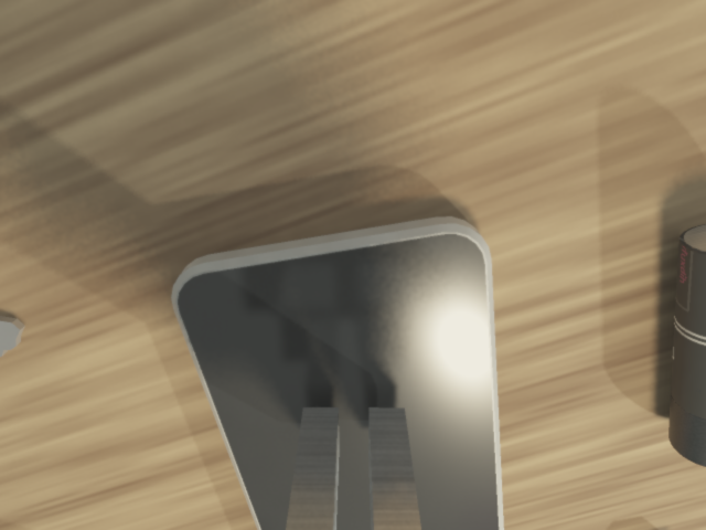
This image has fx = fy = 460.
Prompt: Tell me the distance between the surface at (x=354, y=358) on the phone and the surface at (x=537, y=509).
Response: In the real scene, the surface at (x=354, y=358) on the phone and the surface at (x=537, y=509) are separated by 9.3 cm, point to point.

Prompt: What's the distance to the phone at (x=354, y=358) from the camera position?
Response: The phone at (x=354, y=358) is at a depth of 11.9 cm.

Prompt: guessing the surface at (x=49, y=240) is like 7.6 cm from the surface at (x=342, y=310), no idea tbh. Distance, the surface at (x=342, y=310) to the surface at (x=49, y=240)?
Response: In the real scene, the surface at (x=342, y=310) and the surface at (x=49, y=240) are separated by 7.3 cm, point to point.

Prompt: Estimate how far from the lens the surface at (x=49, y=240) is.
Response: The depth of the surface at (x=49, y=240) is 11.3 cm.

